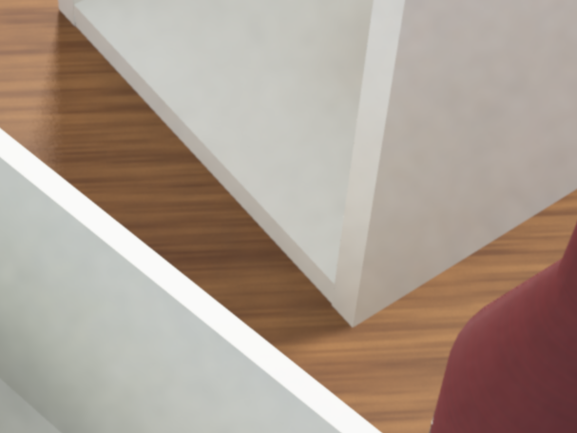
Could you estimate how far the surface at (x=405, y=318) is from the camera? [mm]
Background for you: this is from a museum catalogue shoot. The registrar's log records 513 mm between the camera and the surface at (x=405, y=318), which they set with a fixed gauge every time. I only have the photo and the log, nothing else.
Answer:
513 mm from the camera.
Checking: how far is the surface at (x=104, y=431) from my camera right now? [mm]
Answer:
Depth: 450 mm.
